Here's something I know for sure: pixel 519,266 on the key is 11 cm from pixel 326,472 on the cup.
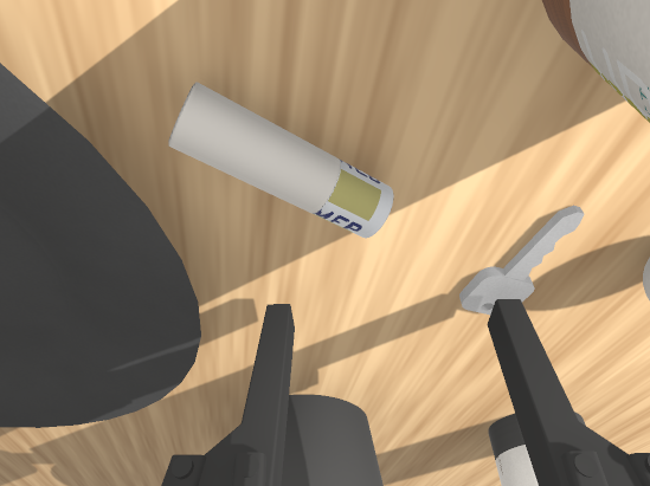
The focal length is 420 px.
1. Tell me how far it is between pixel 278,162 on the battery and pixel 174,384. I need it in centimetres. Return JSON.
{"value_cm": 11}
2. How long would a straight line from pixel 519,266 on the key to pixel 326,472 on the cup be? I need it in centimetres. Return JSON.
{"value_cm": 11}
